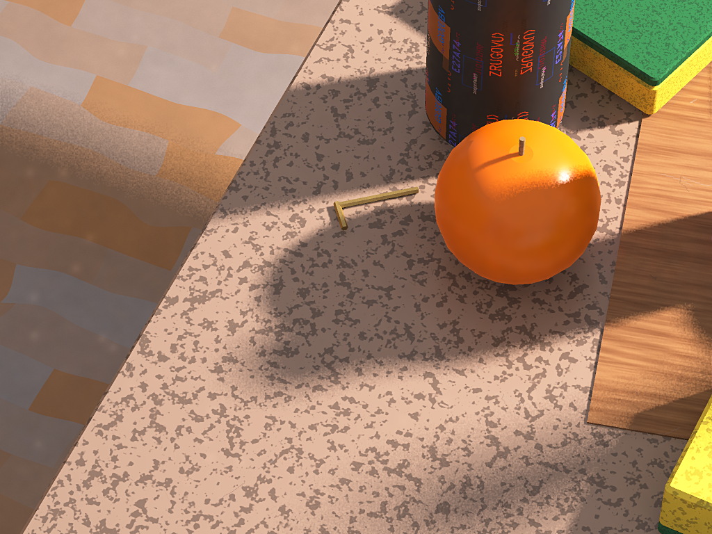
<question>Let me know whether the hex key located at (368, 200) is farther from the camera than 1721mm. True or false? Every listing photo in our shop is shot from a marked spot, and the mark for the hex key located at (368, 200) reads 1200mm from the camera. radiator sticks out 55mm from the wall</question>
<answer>false</answer>
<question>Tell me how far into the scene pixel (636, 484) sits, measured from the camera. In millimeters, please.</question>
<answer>1113mm</answer>
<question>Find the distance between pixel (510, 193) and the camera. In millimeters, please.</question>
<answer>1126mm</answer>
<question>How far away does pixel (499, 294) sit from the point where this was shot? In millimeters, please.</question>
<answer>1172mm</answer>
